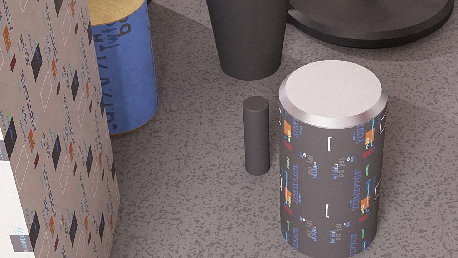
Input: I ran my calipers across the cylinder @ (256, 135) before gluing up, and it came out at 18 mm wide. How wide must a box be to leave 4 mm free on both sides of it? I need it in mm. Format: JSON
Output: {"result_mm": 26}
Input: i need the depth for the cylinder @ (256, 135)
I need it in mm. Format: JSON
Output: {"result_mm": 649}
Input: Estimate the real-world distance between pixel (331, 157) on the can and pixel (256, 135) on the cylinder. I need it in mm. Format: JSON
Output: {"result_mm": 113}
